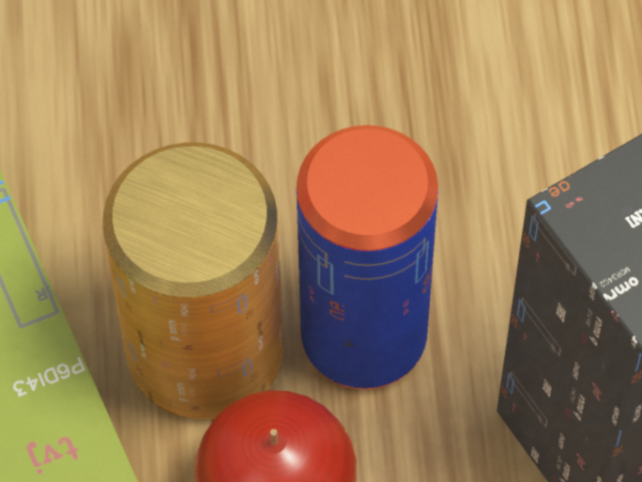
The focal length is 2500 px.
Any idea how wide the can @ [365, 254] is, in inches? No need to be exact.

about 2 inches

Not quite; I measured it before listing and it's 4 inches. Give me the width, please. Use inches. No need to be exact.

4 inches

